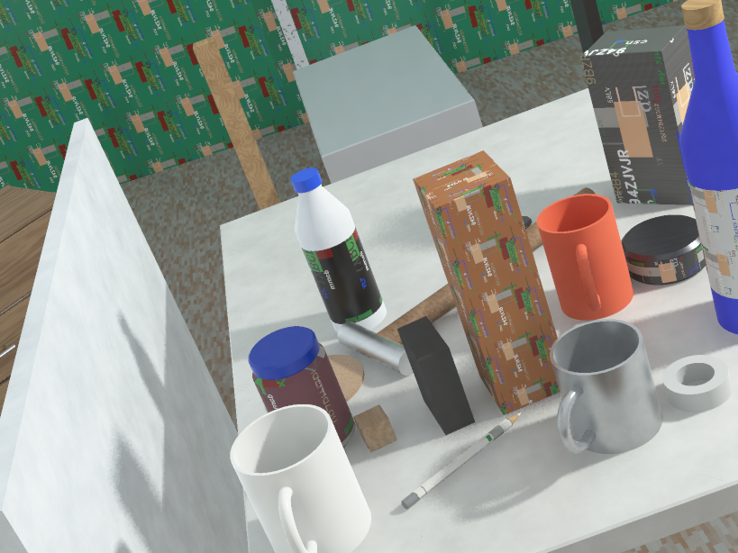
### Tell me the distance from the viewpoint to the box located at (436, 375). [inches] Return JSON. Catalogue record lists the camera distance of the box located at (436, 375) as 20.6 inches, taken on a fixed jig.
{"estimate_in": 20.6}

